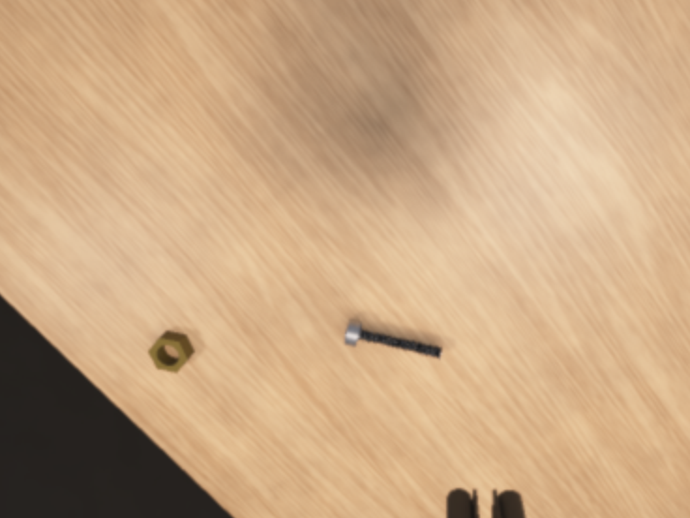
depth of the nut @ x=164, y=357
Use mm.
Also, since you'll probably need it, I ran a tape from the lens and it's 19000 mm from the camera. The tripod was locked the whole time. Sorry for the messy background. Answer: It looks closer to 460 mm, so I'd double-check that 19000 mm.
